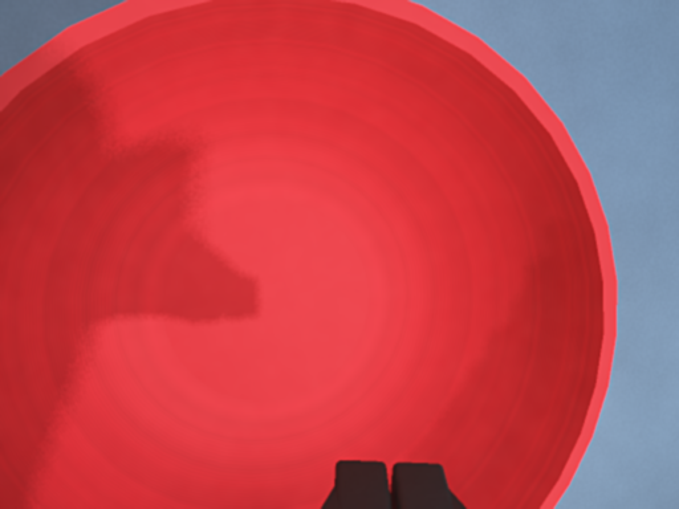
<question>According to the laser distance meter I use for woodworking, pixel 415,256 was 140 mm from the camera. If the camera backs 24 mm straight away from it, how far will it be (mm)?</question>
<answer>164 mm</answer>
